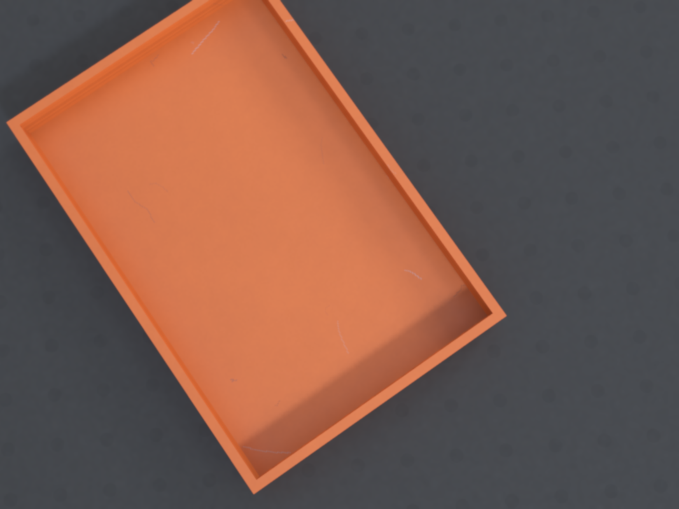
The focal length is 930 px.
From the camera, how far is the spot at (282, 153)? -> 224 mm
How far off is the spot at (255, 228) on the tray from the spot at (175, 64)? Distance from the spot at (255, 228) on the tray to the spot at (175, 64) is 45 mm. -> 45 mm
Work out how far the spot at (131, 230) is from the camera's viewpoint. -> 220 mm
